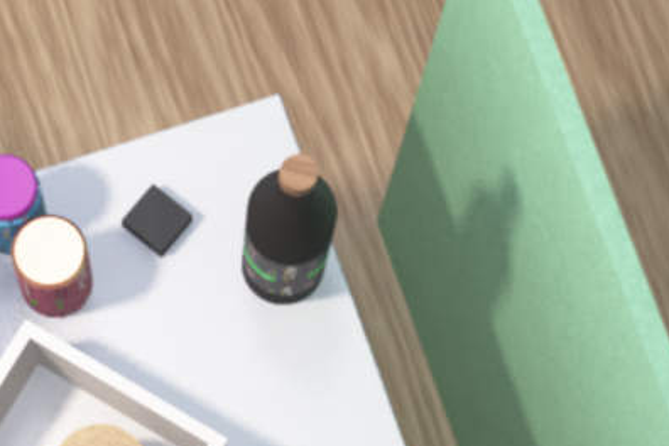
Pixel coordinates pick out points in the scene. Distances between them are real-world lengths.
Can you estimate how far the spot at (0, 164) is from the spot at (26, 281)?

approximately 0.1 m

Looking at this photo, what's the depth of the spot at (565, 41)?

approximately 2.91 m

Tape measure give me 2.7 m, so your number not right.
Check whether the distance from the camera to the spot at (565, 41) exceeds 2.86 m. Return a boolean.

false

